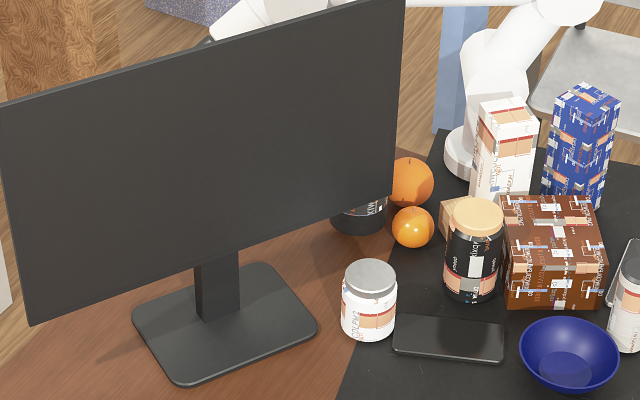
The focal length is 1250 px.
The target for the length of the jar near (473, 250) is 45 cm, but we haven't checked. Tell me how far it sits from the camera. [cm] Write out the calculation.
Real span ≈ 15.1 cm
Endpoints: (466, 302), (480, 197)
Span in pixels = √((480 − 466)² + (302 − 197)²) = 106 px
Distance from the camera = focal length × real span / span in pixels = 1250 × 15.1 / 106 = 178.1 cm
